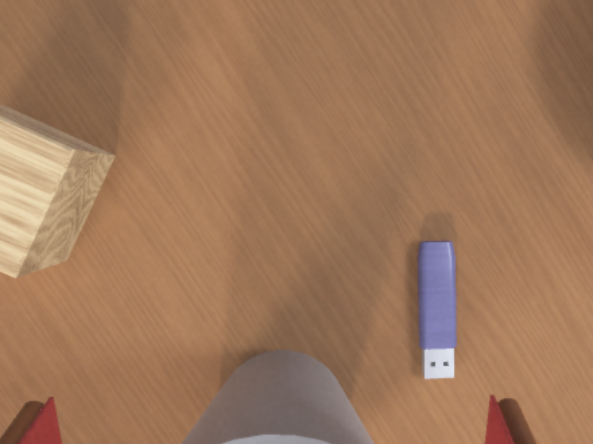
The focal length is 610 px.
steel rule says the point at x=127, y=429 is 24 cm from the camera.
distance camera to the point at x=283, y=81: 23 cm
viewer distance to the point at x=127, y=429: 24 cm
